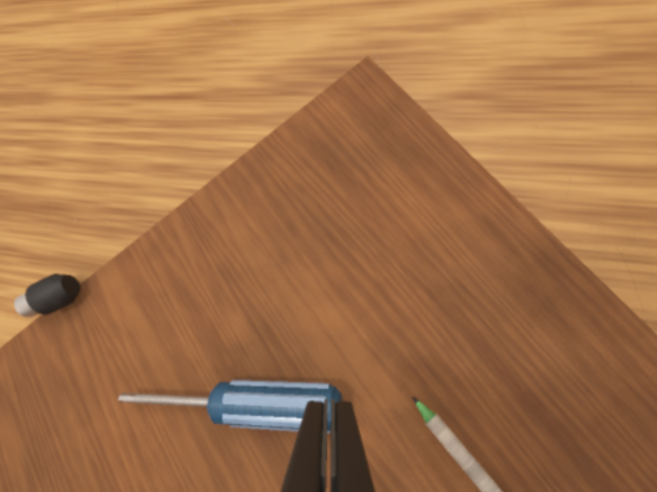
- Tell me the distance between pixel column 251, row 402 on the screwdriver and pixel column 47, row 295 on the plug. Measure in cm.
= 14.3
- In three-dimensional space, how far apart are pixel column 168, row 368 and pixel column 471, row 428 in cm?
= 16.4
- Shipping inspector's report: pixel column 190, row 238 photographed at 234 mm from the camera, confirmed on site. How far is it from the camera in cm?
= 23.4
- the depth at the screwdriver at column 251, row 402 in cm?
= 18
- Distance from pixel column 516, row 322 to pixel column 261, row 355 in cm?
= 13.2
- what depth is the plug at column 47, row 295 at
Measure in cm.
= 22.3
